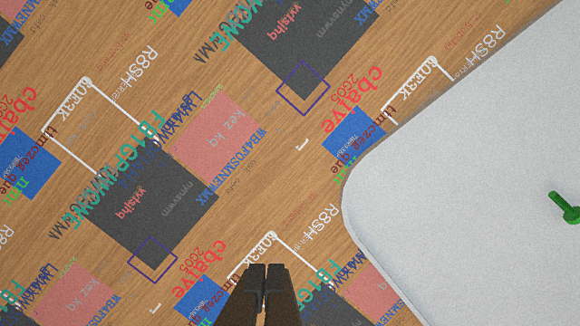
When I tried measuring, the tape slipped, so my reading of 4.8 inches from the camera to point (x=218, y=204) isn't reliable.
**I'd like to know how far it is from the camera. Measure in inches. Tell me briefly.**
The z-distance from the camera to point (x=218, y=204) is 10.9 inches.

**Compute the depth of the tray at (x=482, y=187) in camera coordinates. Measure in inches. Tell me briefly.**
The depth of the tray at (x=482, y=187) is 10.9 inches.

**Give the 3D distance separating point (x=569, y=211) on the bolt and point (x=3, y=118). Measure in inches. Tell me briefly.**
Measured point to point, point (x=569, y=211) on the bolt and point (x=3, y=118) are 15.9 inches apart.

